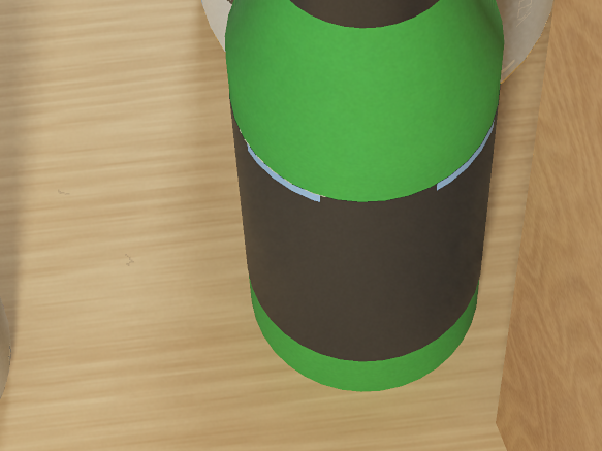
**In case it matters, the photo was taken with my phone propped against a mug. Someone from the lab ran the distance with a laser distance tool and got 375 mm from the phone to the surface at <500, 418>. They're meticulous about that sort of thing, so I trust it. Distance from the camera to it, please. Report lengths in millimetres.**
375

